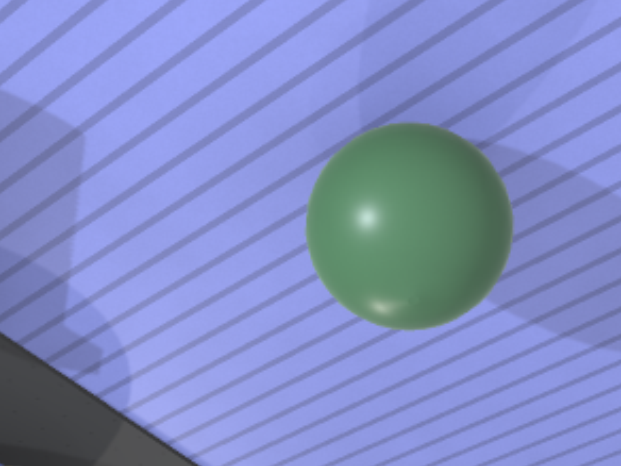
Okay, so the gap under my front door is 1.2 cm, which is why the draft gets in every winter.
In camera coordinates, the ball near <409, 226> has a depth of 16 cm.
